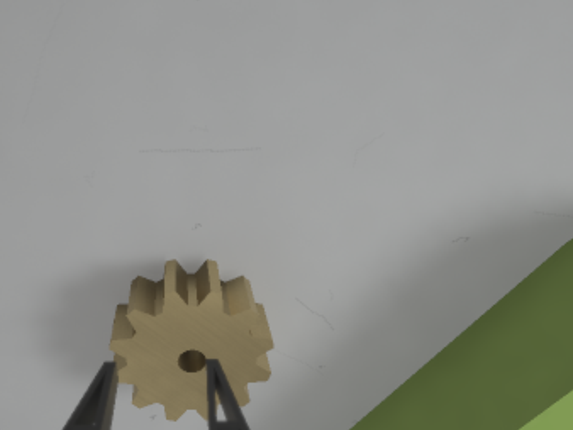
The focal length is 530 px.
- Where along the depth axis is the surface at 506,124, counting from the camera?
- Its depth is about 18.8cm.
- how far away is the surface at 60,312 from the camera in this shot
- Close to 18.2cm.
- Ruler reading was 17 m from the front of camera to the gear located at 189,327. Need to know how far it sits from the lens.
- It looks closer to 16.9cm, so I'd double-check that 17 m.
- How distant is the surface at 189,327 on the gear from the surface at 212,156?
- It's about 5.6cm.
